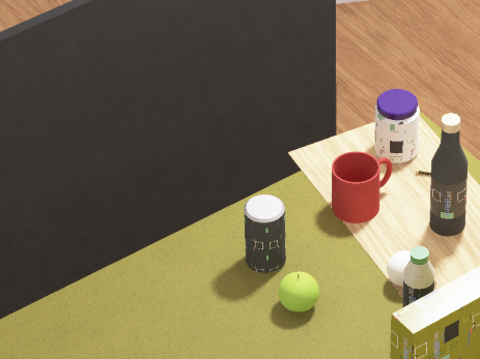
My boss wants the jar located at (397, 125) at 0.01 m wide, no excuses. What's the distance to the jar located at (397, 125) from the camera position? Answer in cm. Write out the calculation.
Actual size: about 7.2 cm
Opposite edges: (375, 126), (418, 126)
Size in pixels = 418 - 375 = 43 px
Focal length: about 2570 px
Distance from the camera = focal length * actual size / size in pixels = 2570 * 7.2 / 43 = 430.3 cm
